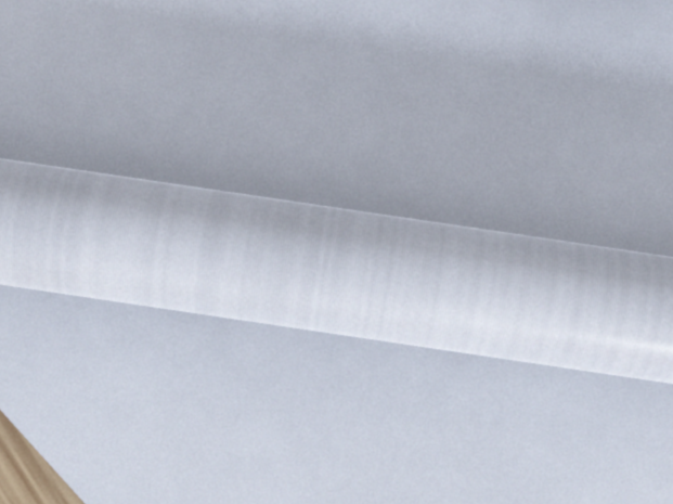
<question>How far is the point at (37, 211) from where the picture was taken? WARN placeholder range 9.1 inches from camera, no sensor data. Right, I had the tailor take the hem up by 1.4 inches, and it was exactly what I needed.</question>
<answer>Roughly 12 inches.</answer>
